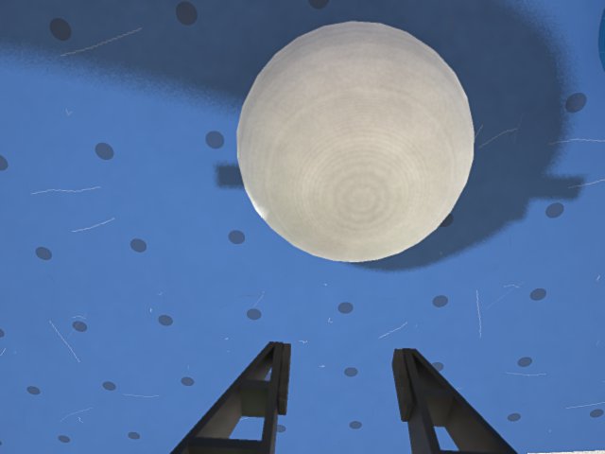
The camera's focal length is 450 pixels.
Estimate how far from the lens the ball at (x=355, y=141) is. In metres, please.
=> 0.098
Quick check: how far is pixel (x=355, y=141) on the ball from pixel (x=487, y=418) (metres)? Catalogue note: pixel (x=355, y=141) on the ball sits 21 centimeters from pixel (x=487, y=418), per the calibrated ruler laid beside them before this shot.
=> 0.21
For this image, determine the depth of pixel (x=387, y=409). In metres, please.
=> 0.241
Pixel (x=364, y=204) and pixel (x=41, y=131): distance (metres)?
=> 0.132
